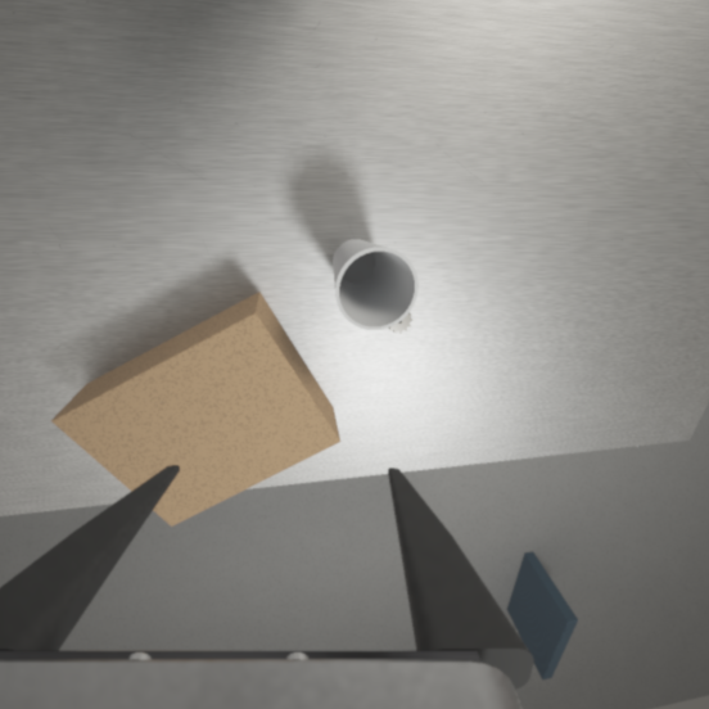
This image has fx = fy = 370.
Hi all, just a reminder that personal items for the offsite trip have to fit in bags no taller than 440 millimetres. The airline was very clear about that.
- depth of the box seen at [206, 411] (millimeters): 377
